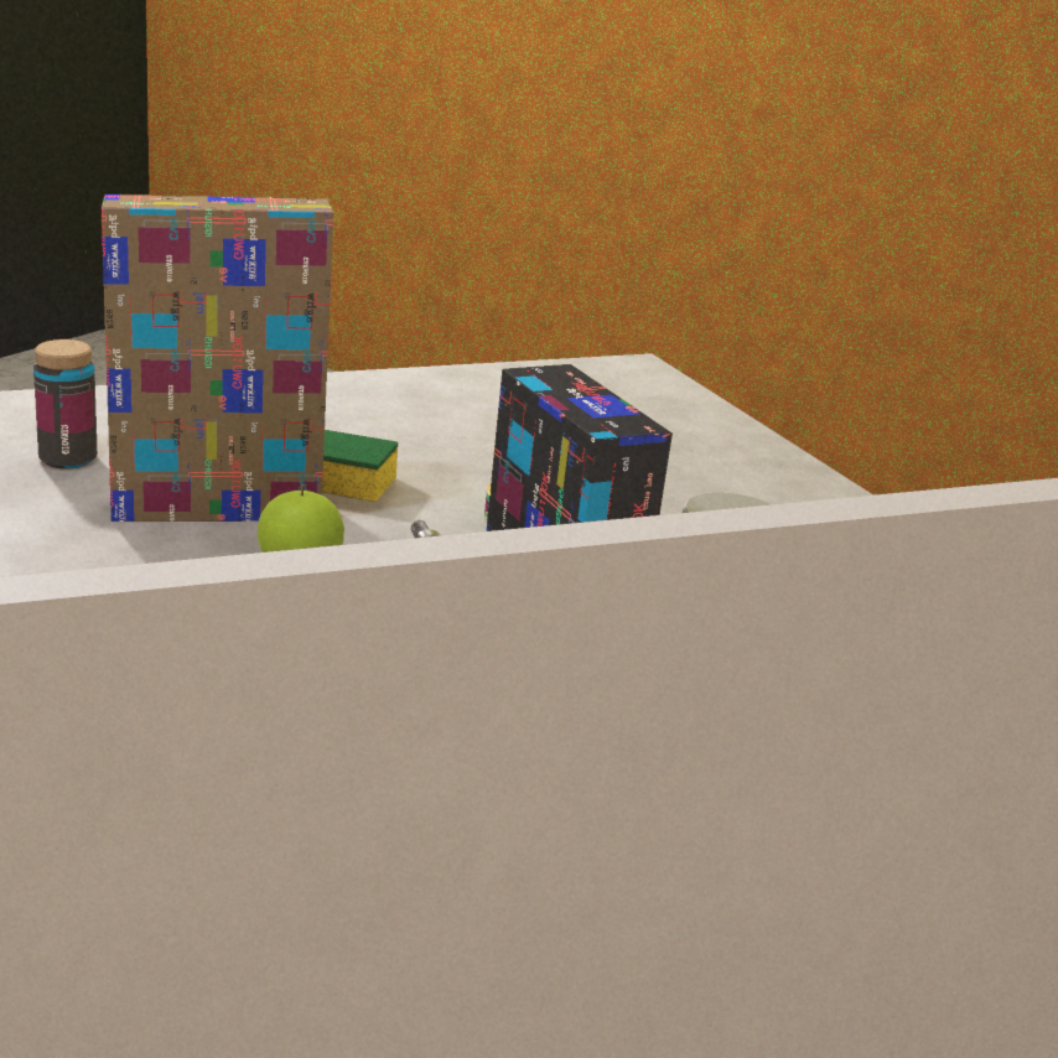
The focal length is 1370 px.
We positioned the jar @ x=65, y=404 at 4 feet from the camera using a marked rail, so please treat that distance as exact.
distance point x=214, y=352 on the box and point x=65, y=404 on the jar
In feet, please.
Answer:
About 0.6 feet
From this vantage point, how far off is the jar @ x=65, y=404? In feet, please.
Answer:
4 feet
